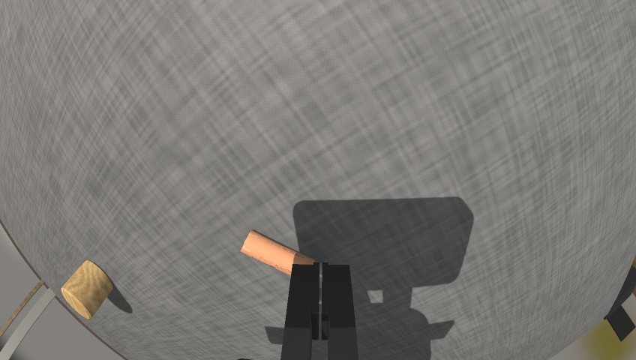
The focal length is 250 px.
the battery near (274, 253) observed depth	10 cm.
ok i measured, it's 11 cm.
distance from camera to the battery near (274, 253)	11 cm.
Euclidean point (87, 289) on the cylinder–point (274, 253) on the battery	17 cm.
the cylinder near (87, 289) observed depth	13 cm.
